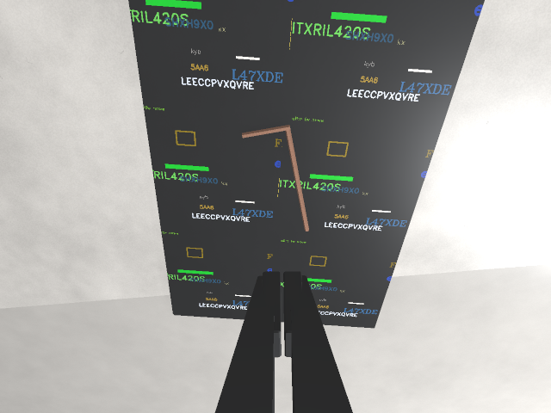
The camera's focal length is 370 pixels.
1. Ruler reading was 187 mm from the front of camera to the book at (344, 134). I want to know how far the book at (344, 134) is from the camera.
187 mm
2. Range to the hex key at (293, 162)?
194 mm
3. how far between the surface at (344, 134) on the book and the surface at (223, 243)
99 mm
